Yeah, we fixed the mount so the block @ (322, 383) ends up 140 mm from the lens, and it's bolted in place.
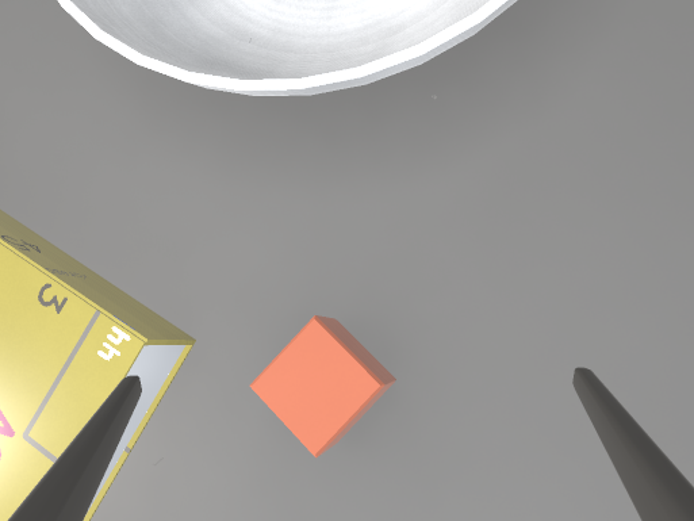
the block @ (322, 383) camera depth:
140 mm
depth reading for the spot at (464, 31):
125 mm
